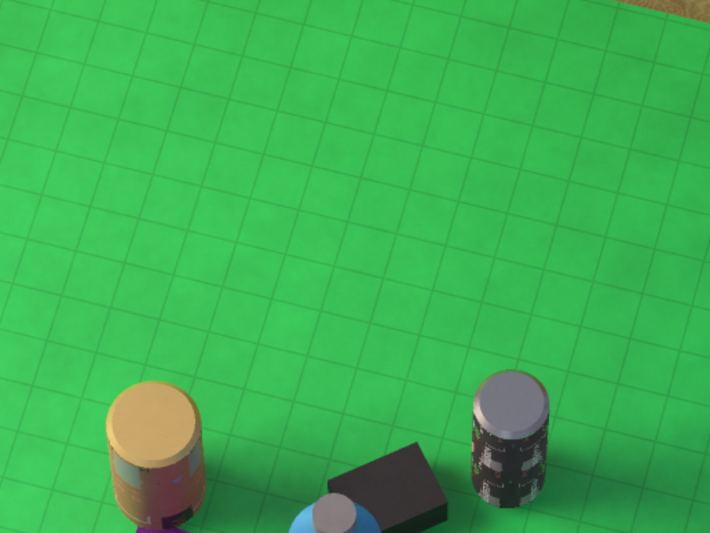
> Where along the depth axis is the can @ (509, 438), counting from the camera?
About 3.8 m
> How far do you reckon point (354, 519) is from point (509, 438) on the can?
About 0.14 m
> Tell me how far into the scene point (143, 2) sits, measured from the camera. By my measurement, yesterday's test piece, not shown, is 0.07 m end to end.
About 4.09 m
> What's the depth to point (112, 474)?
About 3.88 m
